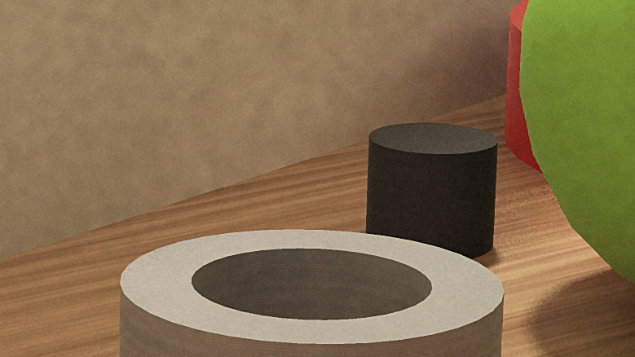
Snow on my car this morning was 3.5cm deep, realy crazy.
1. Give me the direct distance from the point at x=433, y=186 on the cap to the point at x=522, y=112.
7.1cm.
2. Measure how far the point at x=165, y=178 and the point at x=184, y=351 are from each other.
12.5cm.
